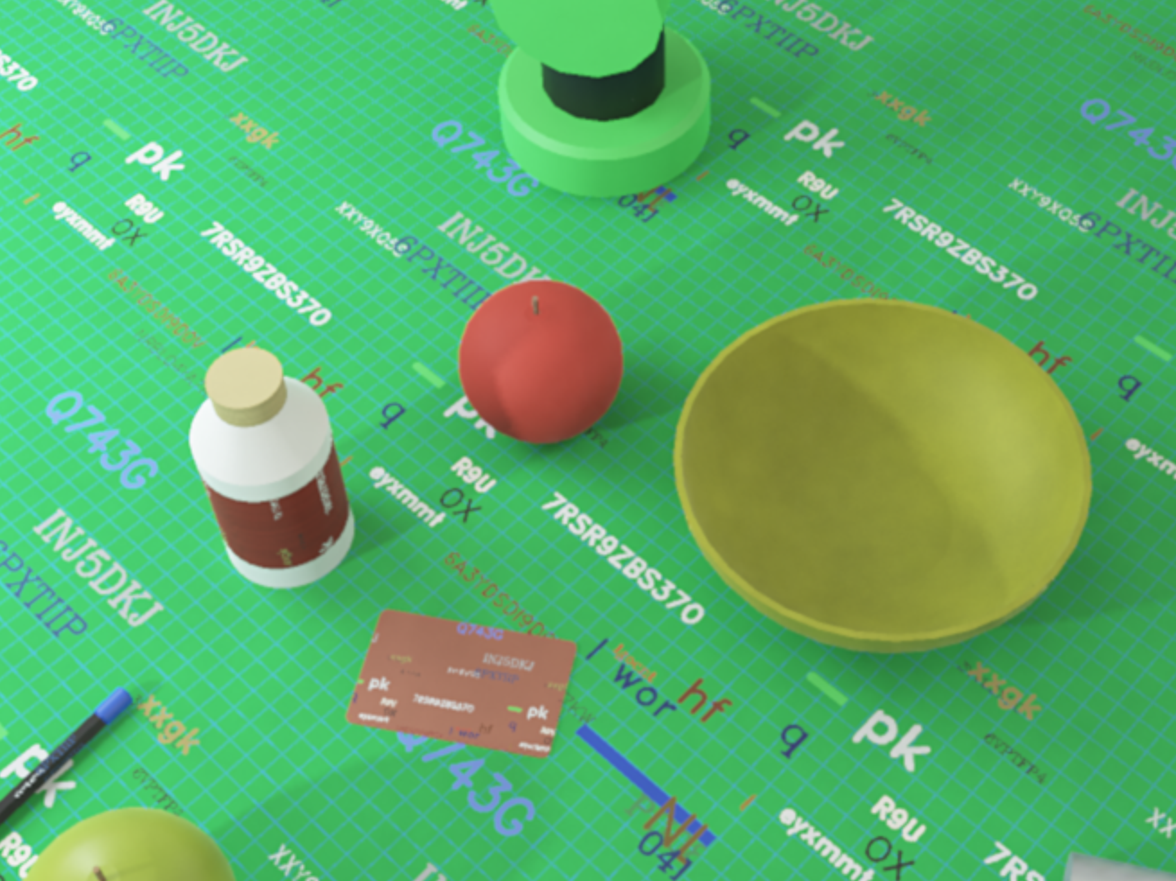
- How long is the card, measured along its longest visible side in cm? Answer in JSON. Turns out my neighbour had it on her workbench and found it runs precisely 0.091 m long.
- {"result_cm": 9.1}
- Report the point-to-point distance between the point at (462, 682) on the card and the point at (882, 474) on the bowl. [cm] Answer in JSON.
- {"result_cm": 22.1}
